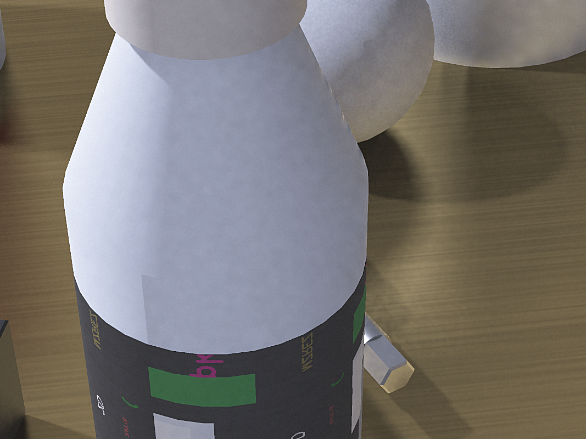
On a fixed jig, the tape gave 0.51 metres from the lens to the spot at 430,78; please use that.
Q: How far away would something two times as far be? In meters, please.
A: 1.02 metres.
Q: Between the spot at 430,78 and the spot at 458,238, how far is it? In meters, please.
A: About 0.081 metres.
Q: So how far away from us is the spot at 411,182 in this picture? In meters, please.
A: About 0.468 metres.
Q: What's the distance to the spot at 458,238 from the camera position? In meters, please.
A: About 0.448 metres.
